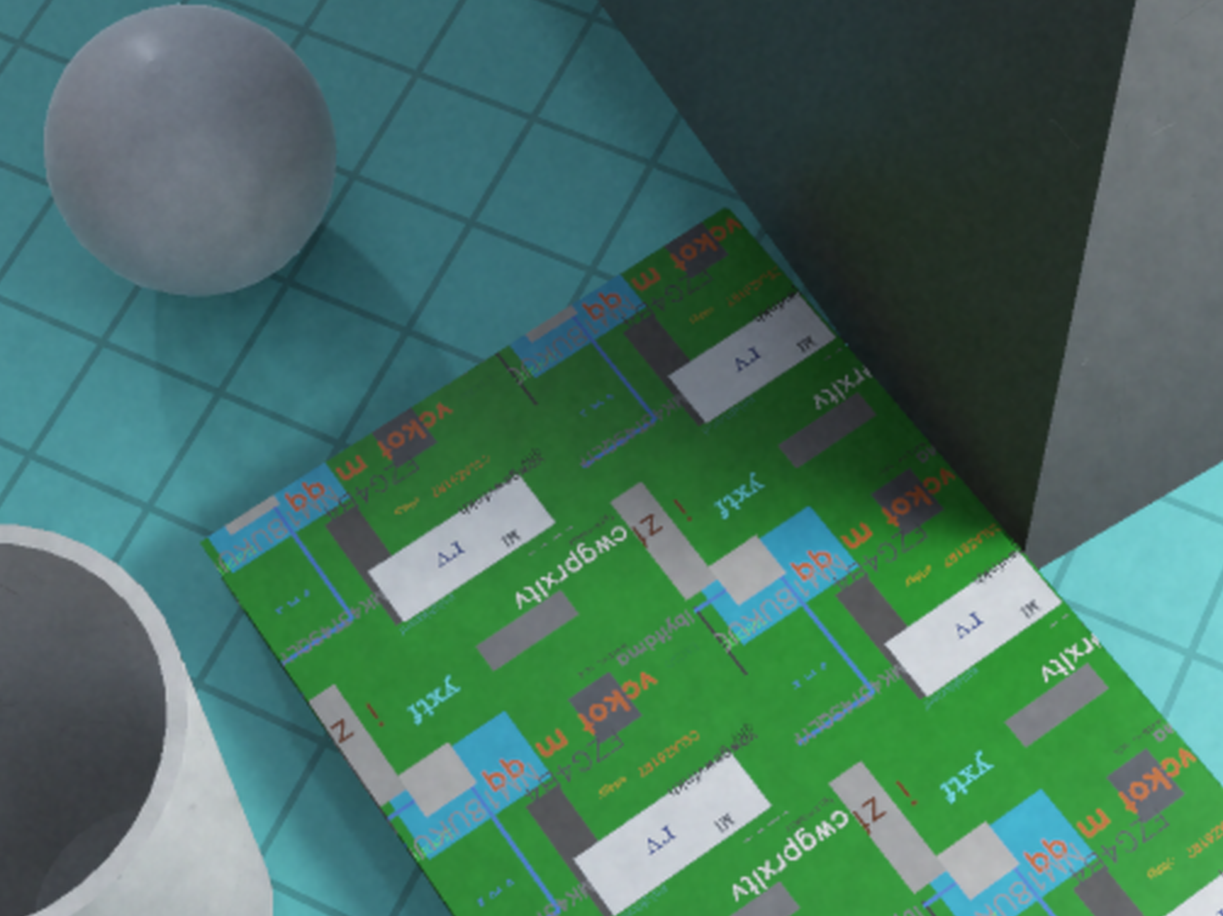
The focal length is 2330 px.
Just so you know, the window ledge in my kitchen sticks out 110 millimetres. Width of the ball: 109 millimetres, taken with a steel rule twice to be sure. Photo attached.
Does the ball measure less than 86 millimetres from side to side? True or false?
False.

